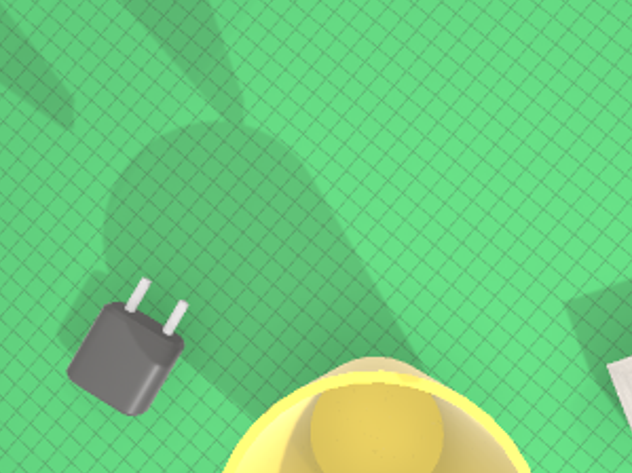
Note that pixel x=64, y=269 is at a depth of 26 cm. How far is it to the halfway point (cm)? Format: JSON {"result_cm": 13}
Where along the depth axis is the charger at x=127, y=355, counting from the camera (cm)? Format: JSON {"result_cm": 23.6}
